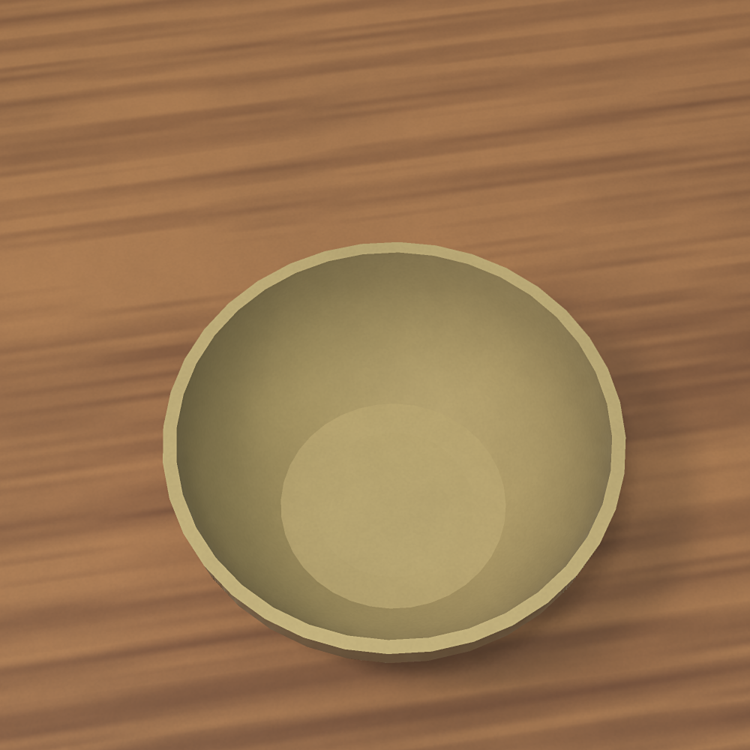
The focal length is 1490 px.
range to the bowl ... 369 mm
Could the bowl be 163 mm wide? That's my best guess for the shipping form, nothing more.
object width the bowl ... 102 mm
